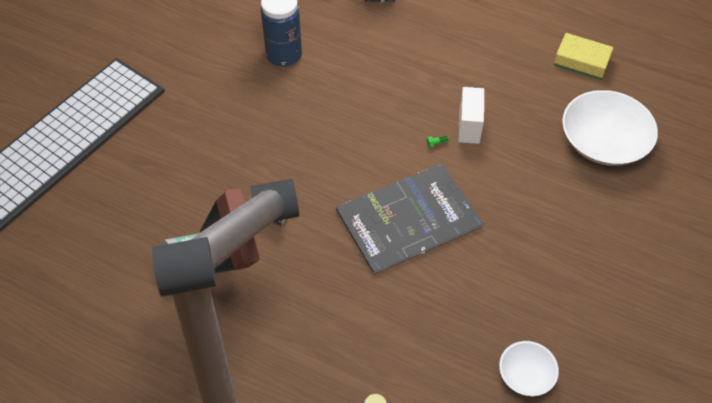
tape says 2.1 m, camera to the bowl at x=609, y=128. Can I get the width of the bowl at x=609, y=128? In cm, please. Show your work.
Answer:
Distance from the camera ≈ 210.0 cm (as stated)
Opposite edges: (563, 128), (657, 128)
Size in pixels = 657 − 563 = 94 px
Focal length ≈ 880 px
Physical size = distance from the camera × size in pixels ÷ focal length = 210.0 × 94 ÷ 880 = 22.4 cm
